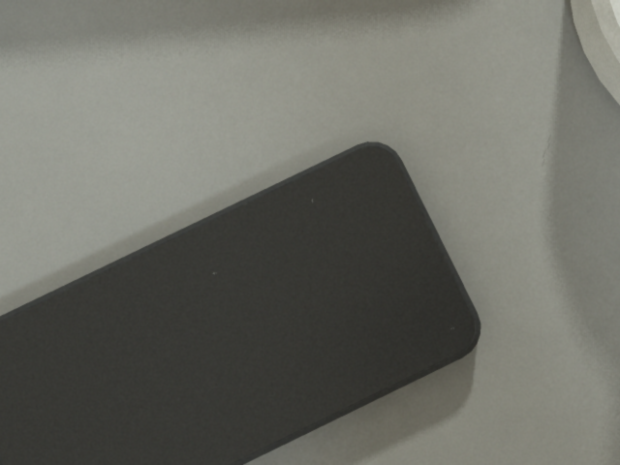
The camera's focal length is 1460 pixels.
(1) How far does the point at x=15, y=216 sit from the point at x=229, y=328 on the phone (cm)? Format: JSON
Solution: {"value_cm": 7.5}
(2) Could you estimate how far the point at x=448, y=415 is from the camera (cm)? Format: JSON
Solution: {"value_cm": 43.6}
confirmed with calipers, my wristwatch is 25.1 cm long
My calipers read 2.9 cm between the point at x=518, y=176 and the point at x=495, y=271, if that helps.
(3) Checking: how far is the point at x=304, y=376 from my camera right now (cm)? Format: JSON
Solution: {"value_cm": 41.6}
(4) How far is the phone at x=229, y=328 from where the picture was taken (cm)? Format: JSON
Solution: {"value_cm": 41.8}
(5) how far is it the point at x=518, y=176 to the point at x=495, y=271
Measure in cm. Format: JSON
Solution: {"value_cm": 2.9}
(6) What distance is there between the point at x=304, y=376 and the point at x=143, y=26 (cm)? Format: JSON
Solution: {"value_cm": 11.5}
